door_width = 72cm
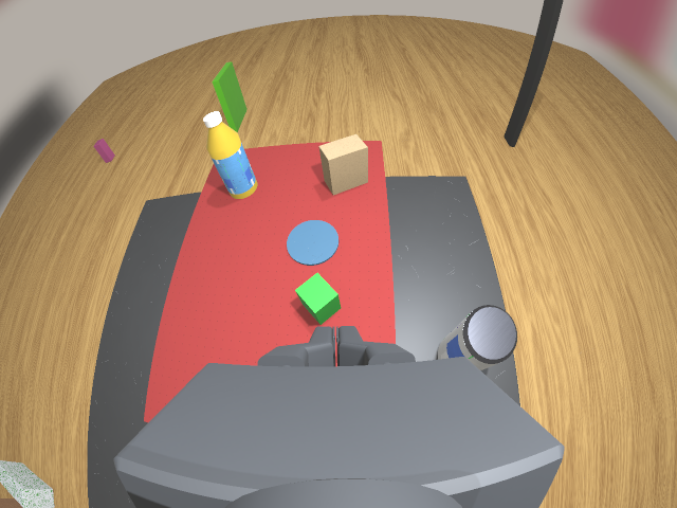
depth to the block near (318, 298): 37.7cm
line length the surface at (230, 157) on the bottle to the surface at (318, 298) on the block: 29.2cm
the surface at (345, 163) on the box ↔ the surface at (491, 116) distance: 182.2cm
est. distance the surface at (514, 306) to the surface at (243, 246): 107.9cm
